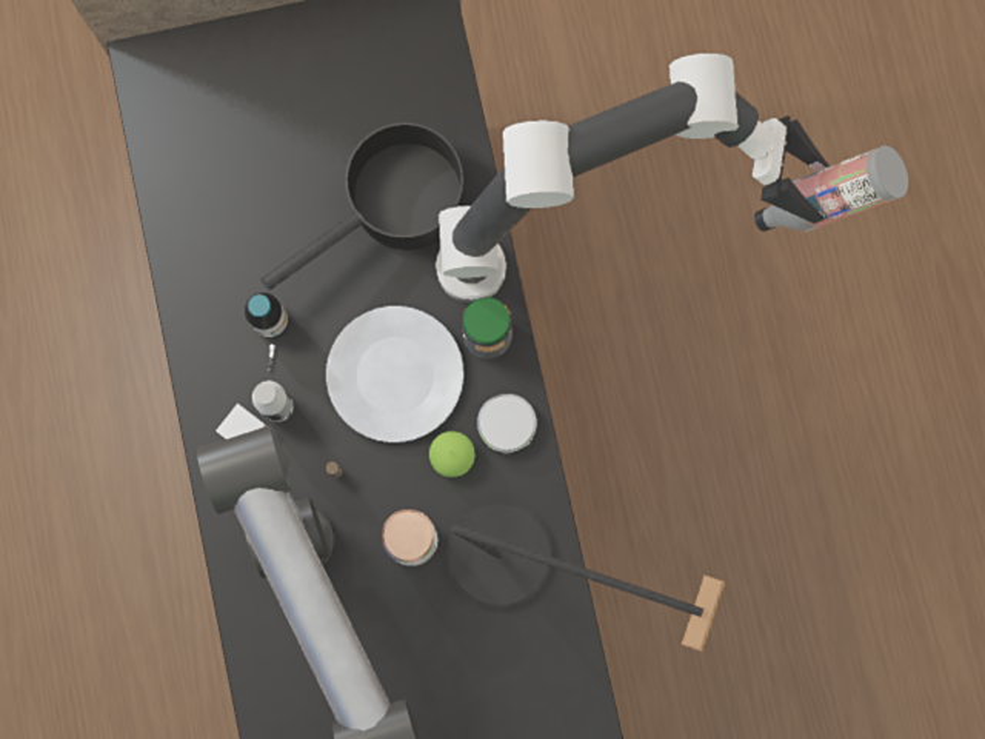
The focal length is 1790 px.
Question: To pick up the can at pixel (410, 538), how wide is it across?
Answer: 0.08 m

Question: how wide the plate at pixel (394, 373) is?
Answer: 0.2 m

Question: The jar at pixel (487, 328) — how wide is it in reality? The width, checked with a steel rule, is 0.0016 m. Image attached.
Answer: That 0.0016 m doesn't fit this picture. I'd estimate 0.07 m.

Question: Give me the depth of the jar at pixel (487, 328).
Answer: 2.51 m

